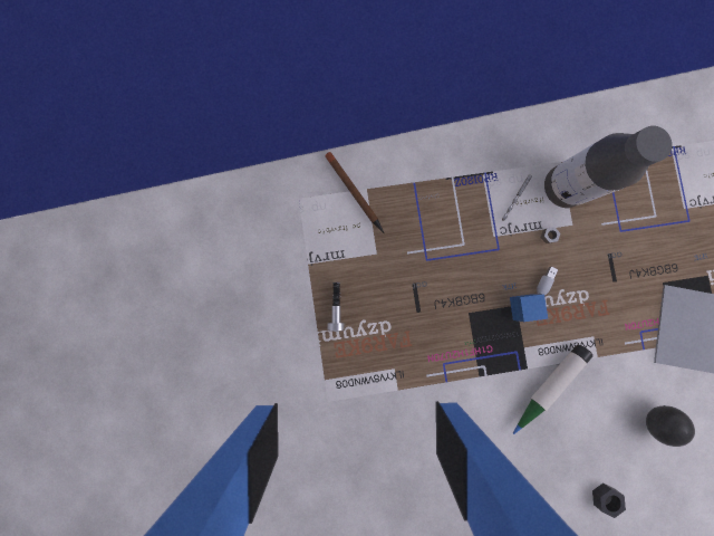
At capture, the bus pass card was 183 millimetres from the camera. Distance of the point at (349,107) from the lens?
The depth is 1221 millimetres.
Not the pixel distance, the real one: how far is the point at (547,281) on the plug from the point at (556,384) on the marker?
About 108 millimetres.
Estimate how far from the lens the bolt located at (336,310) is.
Approximately 398 millimetres.
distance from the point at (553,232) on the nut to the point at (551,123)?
It's about 128 millimetres.
